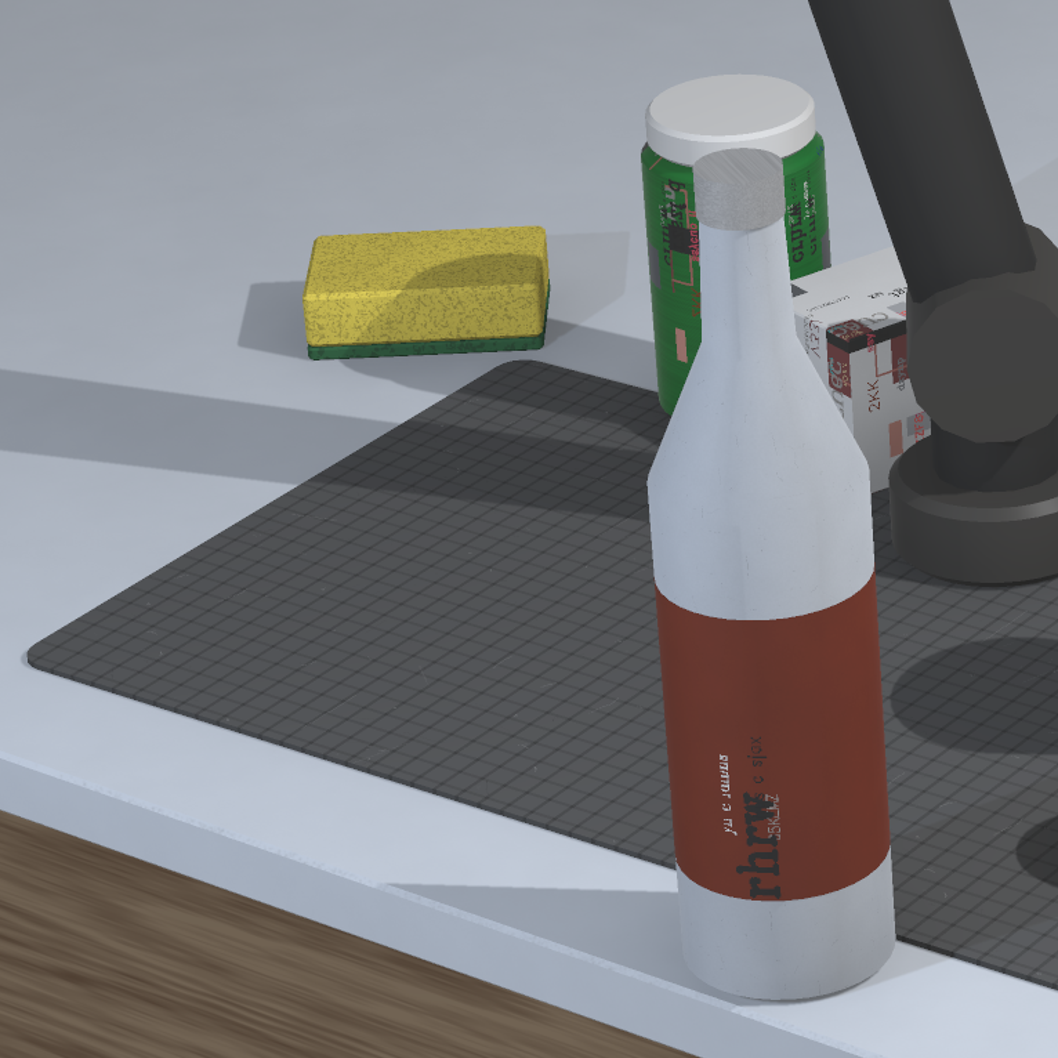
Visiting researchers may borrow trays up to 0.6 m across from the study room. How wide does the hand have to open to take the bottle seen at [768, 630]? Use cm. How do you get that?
Distance from the camera ≈ 199.2 cm
Edges: (656, 580), (873, 567)
Size in pixels = sqrt((873 - 656)^2 + (580 - 567)^2) = 217 px
Focal length ≈ 5830 px
Physical size = distance from the camera * size in pixels / focal length = 199.2 * 217 / 5830 = 7.4 cm
